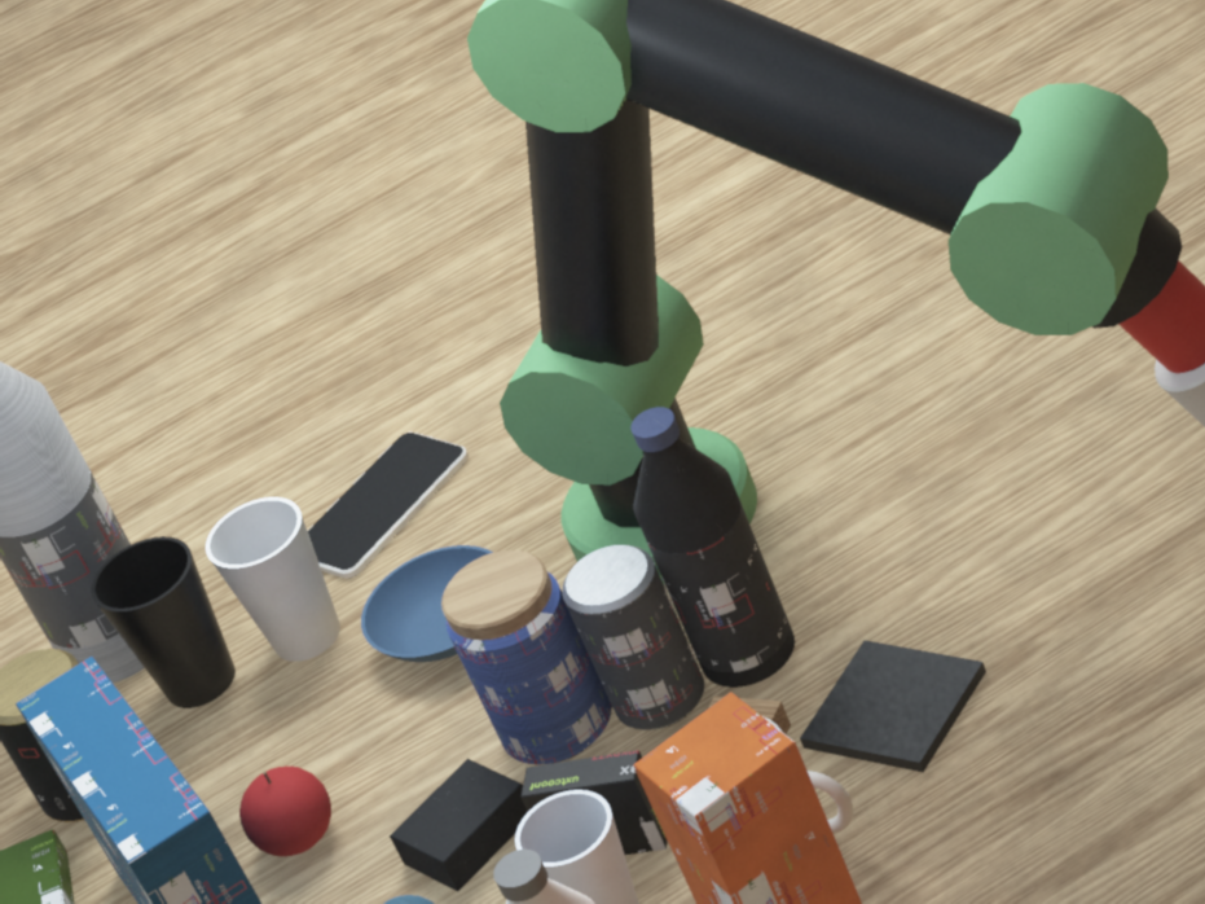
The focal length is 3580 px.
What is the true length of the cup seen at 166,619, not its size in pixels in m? about 0.13 metres
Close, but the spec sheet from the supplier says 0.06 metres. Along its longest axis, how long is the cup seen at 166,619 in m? 0.06 metres
